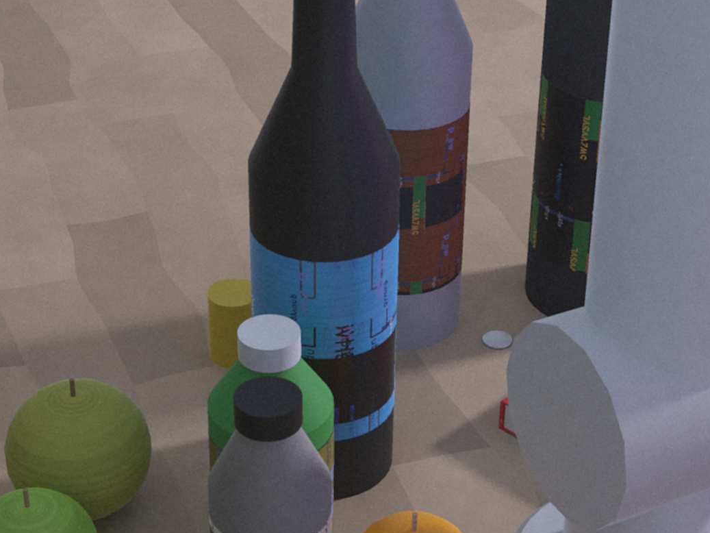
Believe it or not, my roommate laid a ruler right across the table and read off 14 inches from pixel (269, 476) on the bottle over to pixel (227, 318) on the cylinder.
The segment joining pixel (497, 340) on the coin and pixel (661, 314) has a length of 17.5 inches.
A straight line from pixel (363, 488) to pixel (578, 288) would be 10.9 inches long.
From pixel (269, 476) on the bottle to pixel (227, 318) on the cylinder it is 14 inches.
